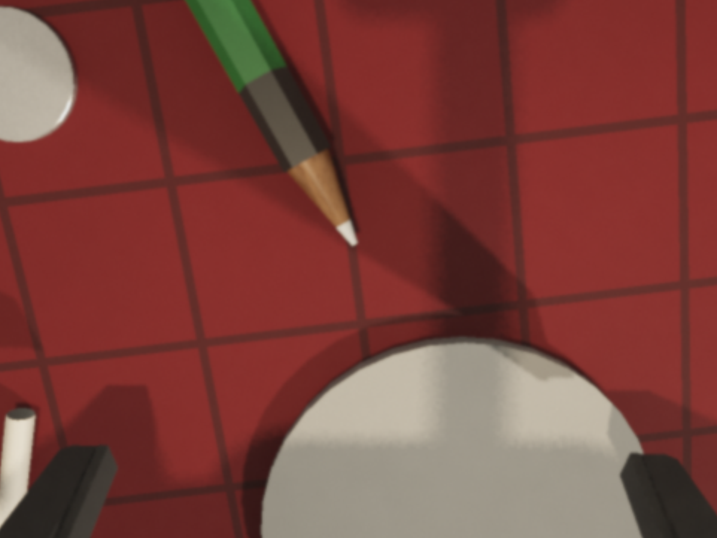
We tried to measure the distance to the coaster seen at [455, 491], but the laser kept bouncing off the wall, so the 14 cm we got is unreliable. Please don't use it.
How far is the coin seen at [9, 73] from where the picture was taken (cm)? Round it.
12 cm.
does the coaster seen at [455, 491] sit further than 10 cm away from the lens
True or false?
True.
